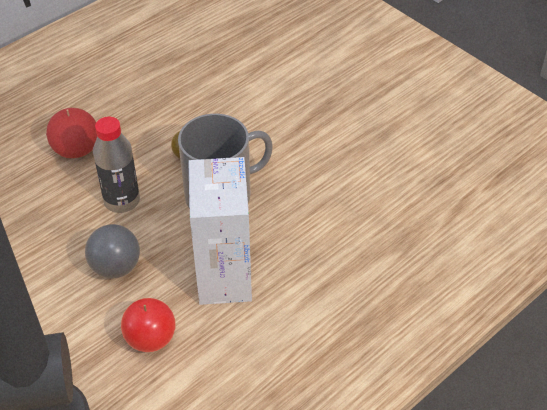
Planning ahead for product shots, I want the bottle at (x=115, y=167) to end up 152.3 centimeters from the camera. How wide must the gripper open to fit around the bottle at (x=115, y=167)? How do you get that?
Depth: about 117.5 cm
Opposite edges: (96, 168), (133, 160)
Apparent size = sqrt((133 - 96)^2 + (168 - 160)^2) = 38 px
Focal length: about 930 px
Physical size = depth * apparent size / focal length = 117.5 * 38 / 930 = 4.8 cm
